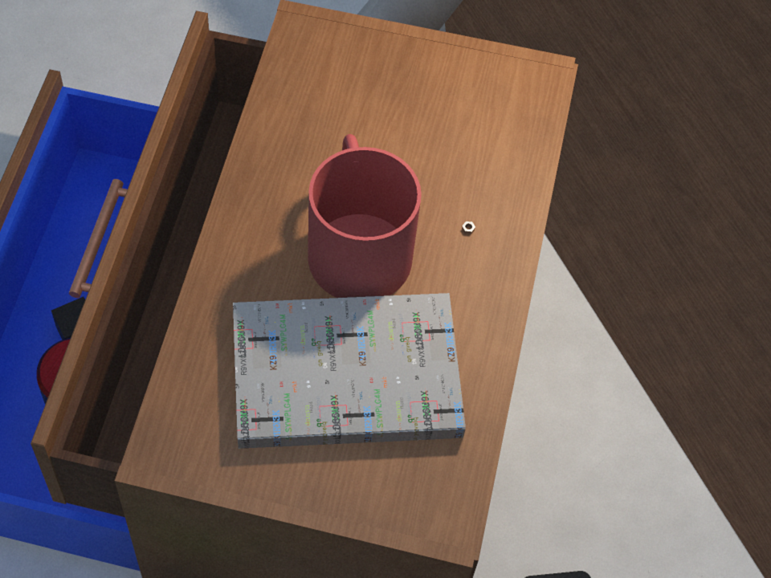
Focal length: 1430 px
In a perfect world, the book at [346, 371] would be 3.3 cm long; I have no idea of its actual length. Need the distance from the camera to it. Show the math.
Physical span ≈ 17.9 cm
Endpoints: (235, 375), (457, 365)
Span in pixels = sqrt((457 - 235)^2 + (375 - 365)^2) = 222 px
Depth = focal length * physical span / span in pixels = 1430 * 17.9 / 222 = 115.3 cm
